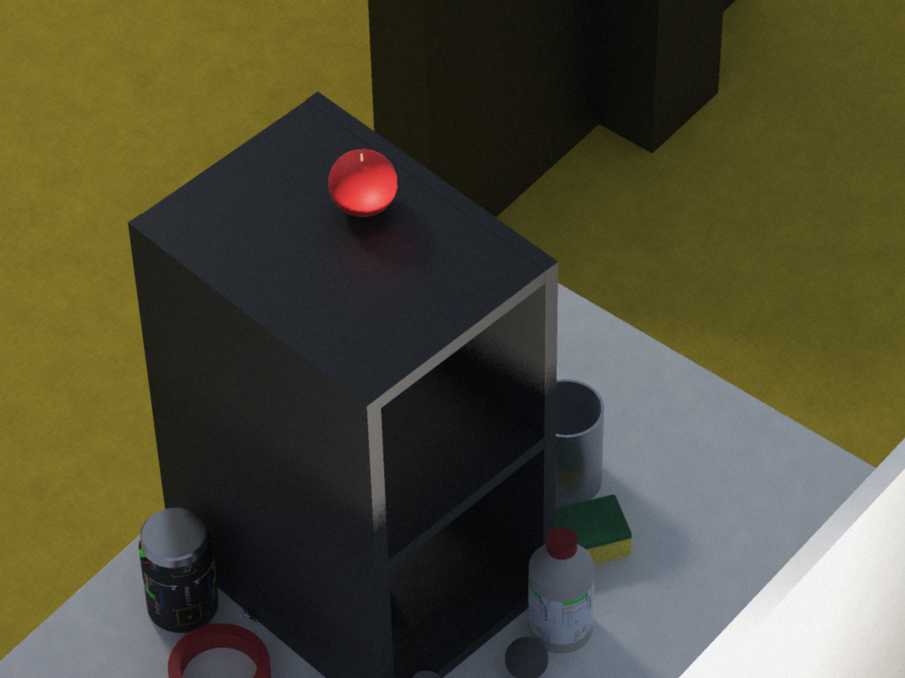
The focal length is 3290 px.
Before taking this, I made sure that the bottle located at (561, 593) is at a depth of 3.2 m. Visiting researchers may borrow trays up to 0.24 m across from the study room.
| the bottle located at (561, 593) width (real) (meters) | 0.06 |
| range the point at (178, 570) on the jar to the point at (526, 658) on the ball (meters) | 0.35 |
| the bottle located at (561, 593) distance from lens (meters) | 3.2 |
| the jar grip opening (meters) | 0.07 |
